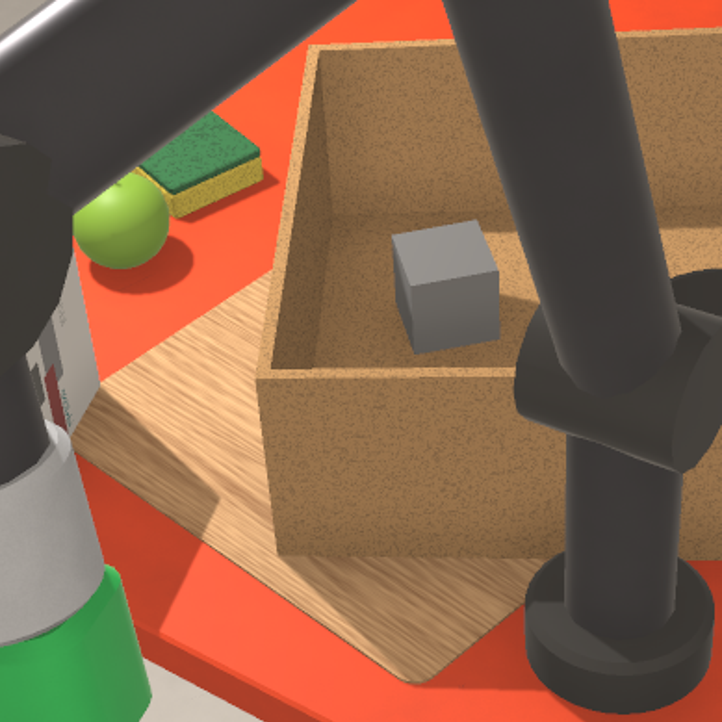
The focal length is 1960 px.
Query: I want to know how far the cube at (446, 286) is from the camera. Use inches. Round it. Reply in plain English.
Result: The range from the camera to the cube at (446, 286) is 42 in.
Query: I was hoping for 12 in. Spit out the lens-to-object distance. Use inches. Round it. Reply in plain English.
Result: The depth at the cube at (446, 286) is 42 in.
